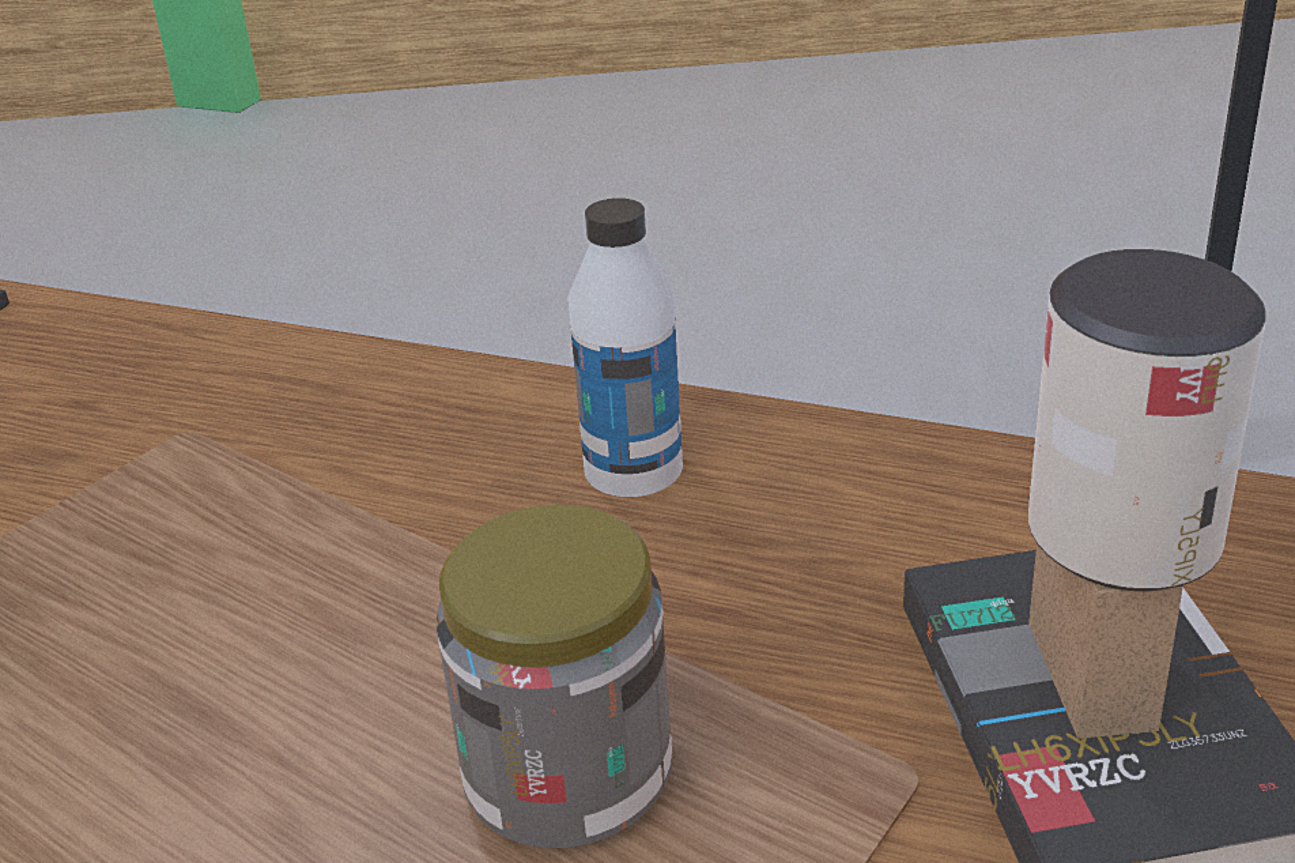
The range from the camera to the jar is 49.8 centimeters.
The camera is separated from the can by 47.8 centimeters.
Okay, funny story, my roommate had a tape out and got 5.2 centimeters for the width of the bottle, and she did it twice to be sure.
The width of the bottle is 5.2 centimeters.
